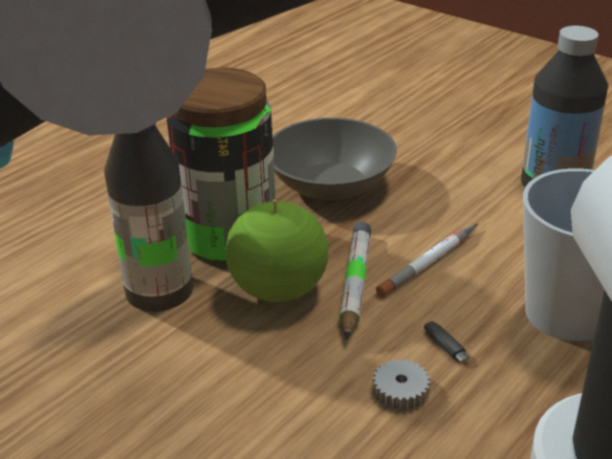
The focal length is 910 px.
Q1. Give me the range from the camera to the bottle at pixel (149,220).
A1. 632 millimeters from the camera.

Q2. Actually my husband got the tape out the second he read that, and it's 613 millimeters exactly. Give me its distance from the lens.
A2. The camera is 613 millimeters from the bottle at pixel (149,220).

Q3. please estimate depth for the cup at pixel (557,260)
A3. That's 582 millimeters.

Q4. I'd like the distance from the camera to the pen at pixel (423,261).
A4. 687 millimeters from the camera.

